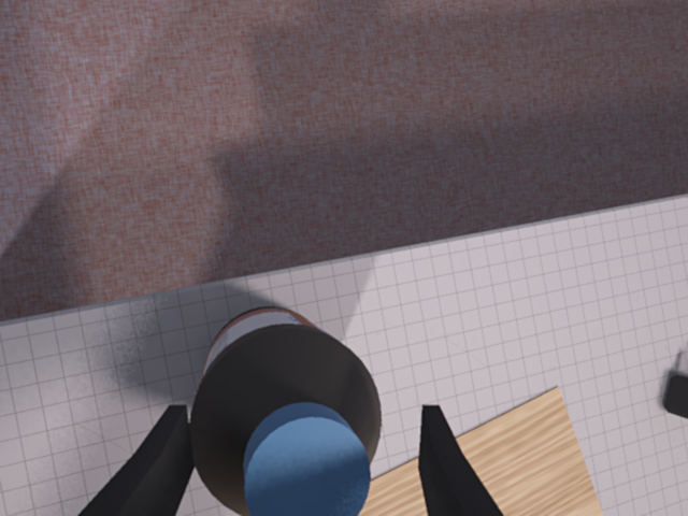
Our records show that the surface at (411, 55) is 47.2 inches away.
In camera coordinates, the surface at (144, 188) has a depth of 41.4 inches.
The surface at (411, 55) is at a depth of 47.2 inches.
